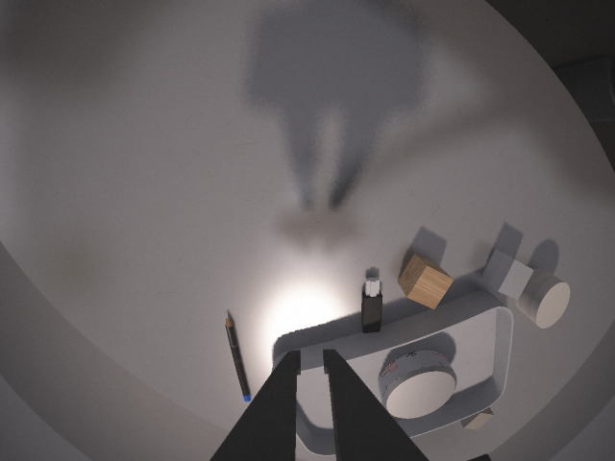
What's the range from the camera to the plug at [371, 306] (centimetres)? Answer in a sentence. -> The distance from the camera to the plug at [371, 306] is 23.5cm.
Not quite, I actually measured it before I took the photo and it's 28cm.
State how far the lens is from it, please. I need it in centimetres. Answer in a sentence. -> The plug at [371, 306] is at a depth of 28cm.
